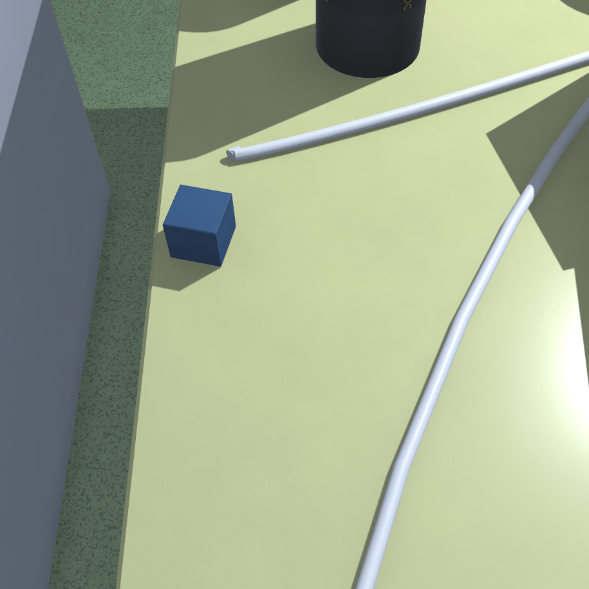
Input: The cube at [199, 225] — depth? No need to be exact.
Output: 0.34 meters
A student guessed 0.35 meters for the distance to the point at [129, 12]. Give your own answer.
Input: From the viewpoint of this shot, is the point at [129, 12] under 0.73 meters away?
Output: no
